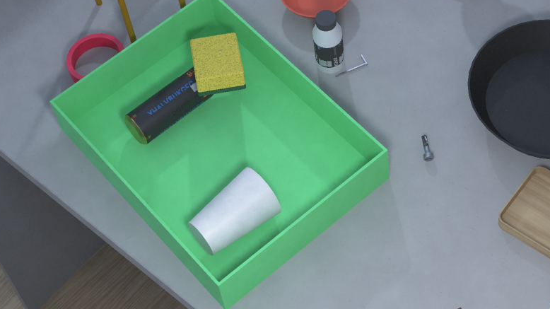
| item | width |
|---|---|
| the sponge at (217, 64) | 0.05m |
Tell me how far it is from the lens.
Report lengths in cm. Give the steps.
Real size ~ 5.0 cm (your figure)
Opposite edges: (193, 68), (241, 60)
Size in pixels = sqrt((241 - 193)**2 + (68 - 60)**2) = 49 px
Focal length ~ 1270 px
Depth = focal length * real size / size in pixels = 1270 * 5.0 / 49 = 129.6 cm
